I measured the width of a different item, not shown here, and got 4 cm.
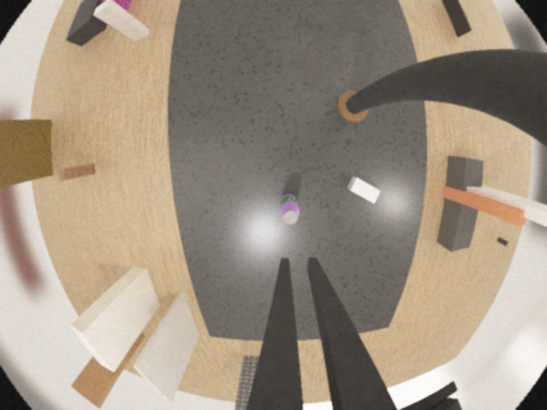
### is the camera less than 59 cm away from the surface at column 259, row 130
yes

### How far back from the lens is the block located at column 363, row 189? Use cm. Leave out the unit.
50

